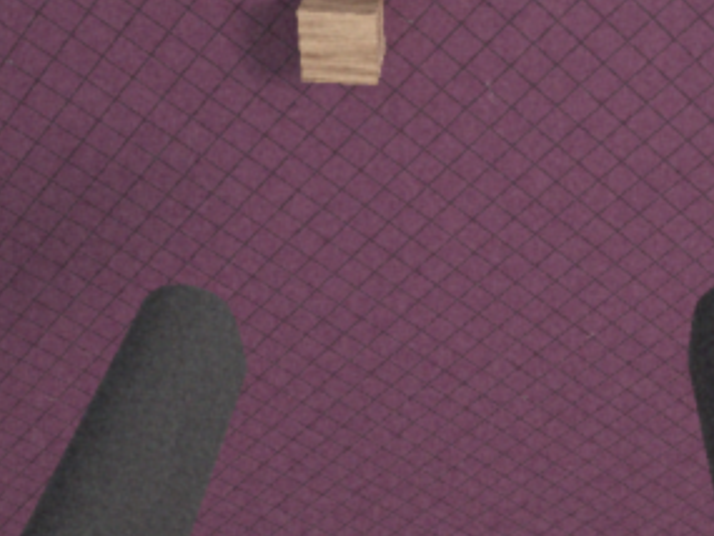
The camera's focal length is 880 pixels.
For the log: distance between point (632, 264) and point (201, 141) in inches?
5.5
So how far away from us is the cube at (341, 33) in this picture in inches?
8.8
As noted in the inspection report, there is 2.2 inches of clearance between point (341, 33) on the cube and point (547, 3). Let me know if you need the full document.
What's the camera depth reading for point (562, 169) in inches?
10.2
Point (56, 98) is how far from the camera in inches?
10.5
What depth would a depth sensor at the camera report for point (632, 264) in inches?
11
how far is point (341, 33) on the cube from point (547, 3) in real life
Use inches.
2.2
